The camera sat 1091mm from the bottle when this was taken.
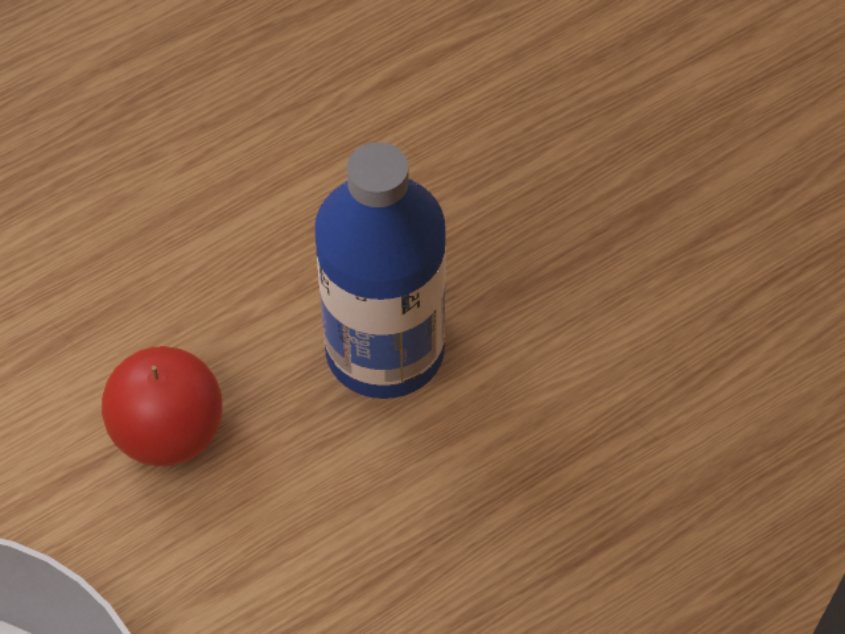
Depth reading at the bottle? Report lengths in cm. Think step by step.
Depth ≈ 109.1 cm (as stated)
Answer: 109.1 cm
